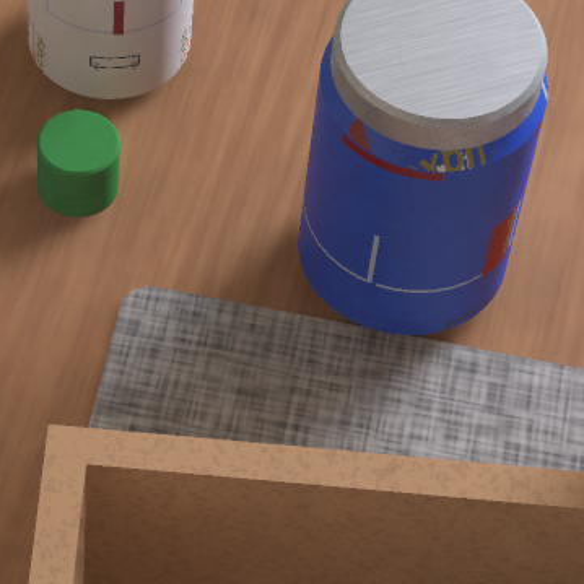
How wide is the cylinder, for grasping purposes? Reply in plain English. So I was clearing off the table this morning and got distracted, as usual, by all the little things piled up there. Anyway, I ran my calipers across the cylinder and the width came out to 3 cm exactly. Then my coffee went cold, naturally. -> You said it's 3 cm.
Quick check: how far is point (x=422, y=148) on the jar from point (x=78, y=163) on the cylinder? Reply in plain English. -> It comes to 15 cm.
